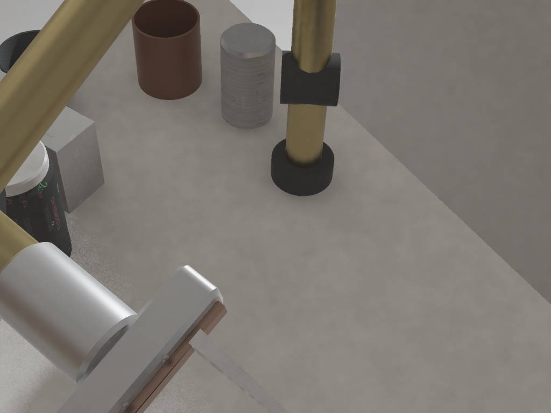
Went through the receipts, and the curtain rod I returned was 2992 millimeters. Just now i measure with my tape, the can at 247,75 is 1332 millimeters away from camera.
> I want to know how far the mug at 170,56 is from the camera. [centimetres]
139.6 centimeters.
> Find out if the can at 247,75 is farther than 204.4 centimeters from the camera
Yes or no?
No.
